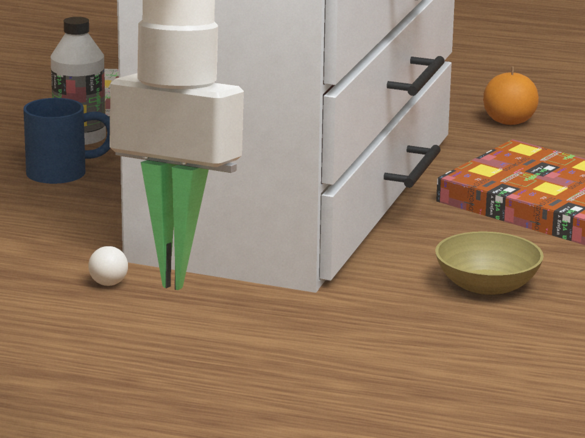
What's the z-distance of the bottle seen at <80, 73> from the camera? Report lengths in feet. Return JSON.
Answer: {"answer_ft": 8}
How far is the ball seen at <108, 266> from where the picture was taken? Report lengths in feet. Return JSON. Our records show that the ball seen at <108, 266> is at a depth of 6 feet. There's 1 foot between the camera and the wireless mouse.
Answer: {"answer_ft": 6}
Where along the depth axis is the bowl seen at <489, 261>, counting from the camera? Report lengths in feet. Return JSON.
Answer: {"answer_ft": 6}
